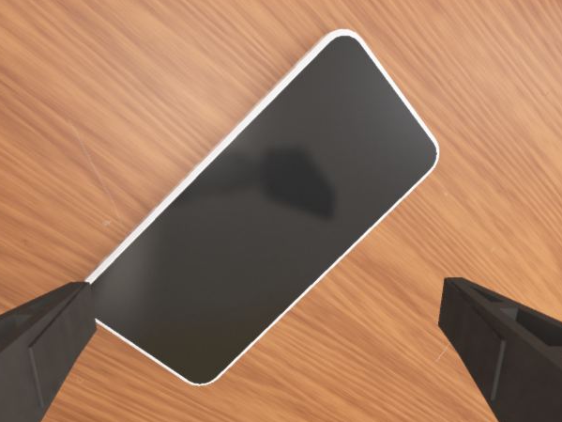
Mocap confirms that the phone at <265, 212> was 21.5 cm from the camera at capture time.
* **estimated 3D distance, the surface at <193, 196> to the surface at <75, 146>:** 6 cm
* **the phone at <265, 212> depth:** 21.5 cm
